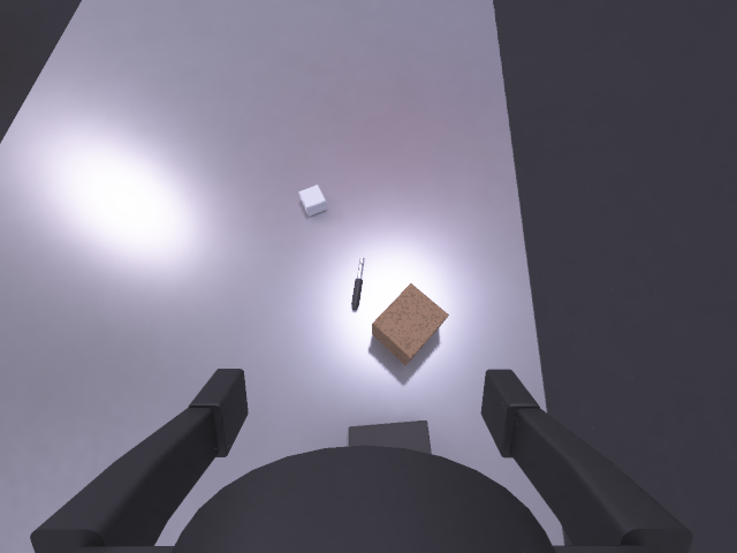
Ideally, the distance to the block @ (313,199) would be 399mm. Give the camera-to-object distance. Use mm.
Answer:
450
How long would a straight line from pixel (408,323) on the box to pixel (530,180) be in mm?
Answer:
1304
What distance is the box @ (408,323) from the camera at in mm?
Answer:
351
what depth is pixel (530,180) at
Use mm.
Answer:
1407
